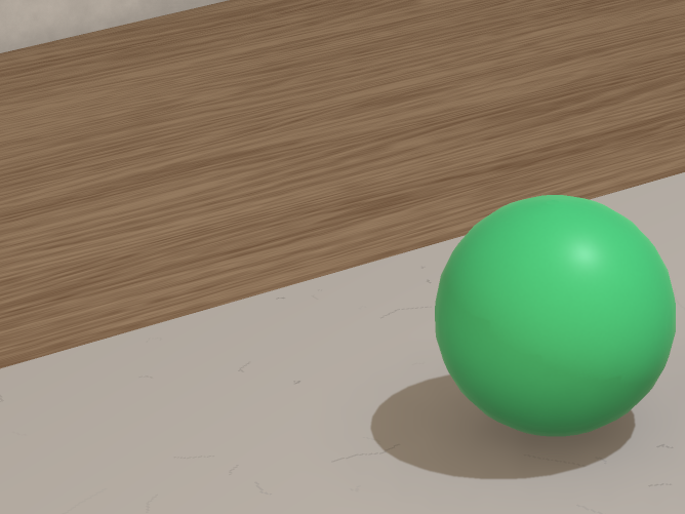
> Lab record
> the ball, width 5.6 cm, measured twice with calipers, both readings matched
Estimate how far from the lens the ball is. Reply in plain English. The depth is 44.4 cm.
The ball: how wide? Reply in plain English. 5.6 cm
